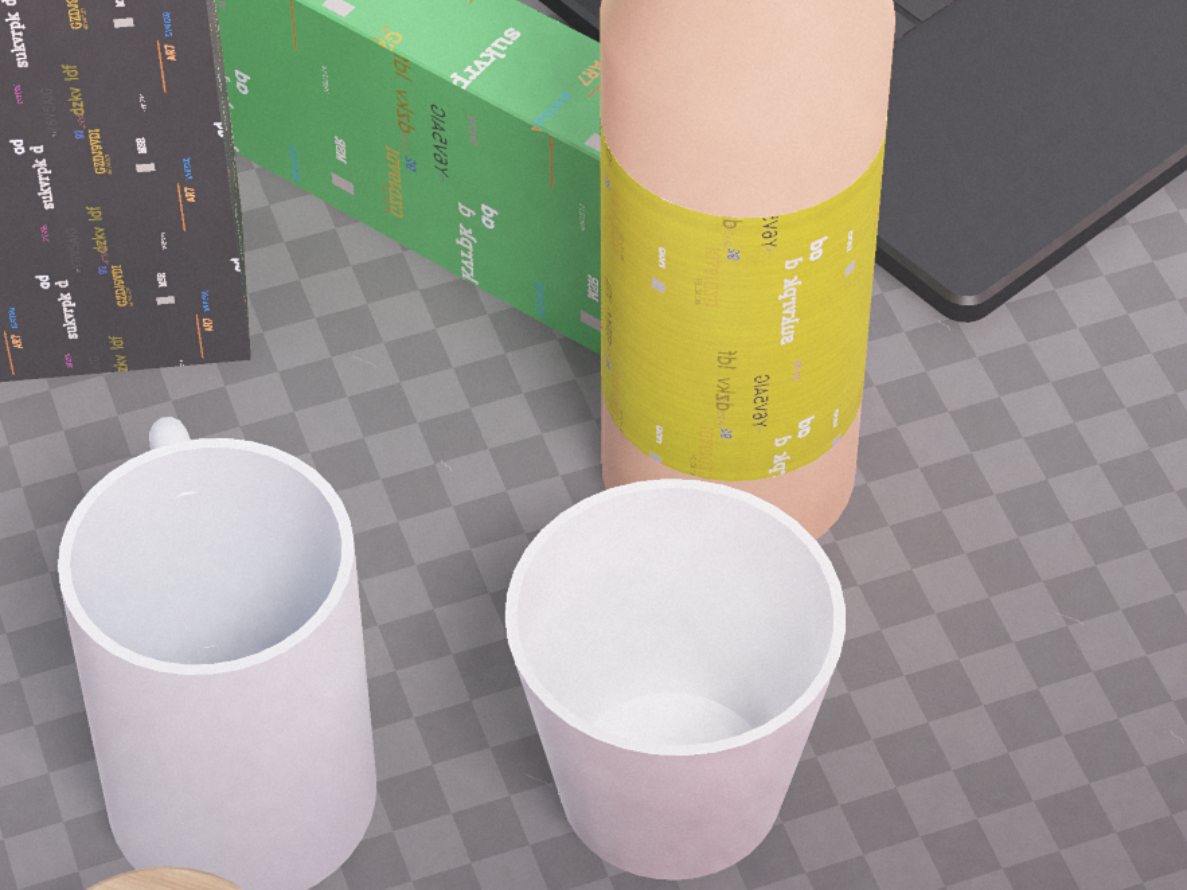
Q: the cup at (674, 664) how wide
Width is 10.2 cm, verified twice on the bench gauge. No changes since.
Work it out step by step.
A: Actual span = 10.2 cm (your figure)
So the width is 10.2 cm.
